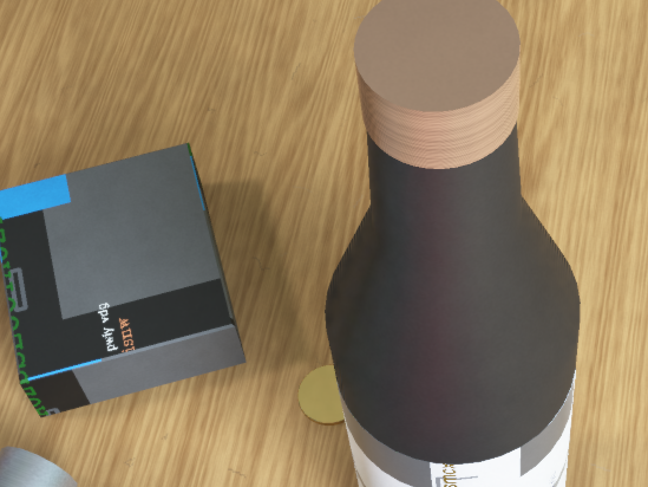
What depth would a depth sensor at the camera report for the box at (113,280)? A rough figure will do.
49 centimetres
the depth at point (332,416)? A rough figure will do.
48 centimetres
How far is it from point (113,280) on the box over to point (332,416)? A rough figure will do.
9 centimetres
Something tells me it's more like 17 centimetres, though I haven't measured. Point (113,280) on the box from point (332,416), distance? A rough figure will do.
9 centimetres
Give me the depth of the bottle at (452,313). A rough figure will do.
31 centimetres
